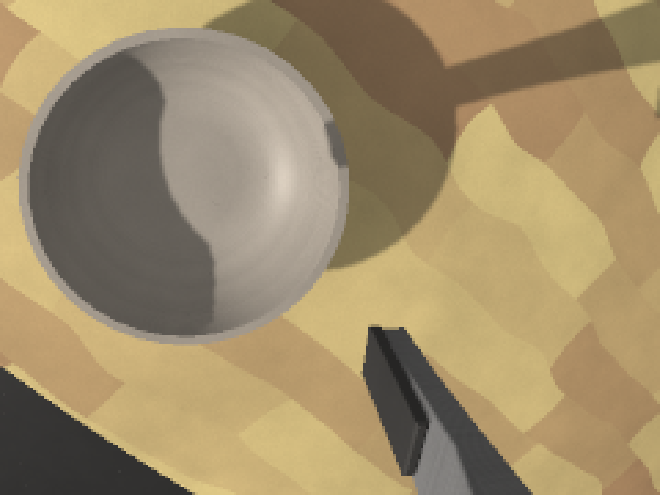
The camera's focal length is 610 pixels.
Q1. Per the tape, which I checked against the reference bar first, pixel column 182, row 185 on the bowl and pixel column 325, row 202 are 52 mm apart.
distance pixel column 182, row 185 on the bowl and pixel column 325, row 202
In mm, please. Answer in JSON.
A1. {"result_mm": 52}

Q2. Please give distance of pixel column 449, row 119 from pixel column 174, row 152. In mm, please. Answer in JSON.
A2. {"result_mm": 105}

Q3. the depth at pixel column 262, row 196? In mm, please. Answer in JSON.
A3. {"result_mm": 219}

